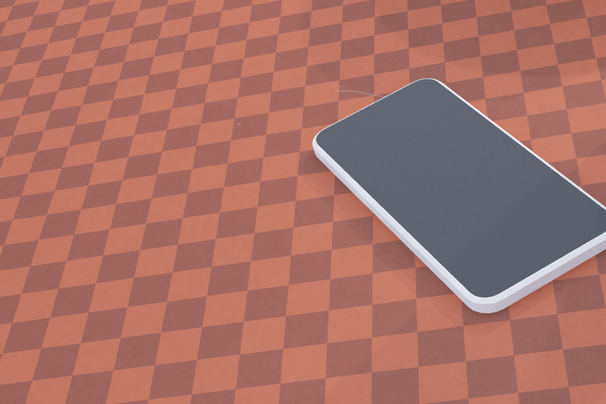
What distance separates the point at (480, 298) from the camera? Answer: ~0.455 m
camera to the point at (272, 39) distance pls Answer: ~0.647 m
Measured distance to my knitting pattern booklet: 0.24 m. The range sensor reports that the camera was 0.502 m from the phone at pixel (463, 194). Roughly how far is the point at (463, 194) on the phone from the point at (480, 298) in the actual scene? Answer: ~0.062 m
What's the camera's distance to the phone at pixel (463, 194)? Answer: 0.502 m
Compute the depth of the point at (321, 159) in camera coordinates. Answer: ~0.552 m
